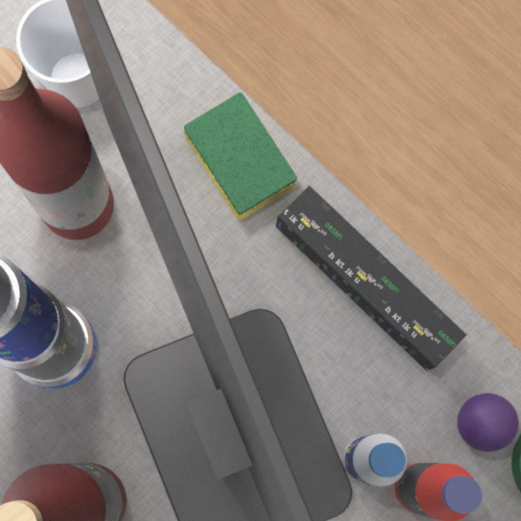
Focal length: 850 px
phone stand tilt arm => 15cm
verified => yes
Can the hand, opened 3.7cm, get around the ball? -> no
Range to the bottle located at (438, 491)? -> 70.7cm
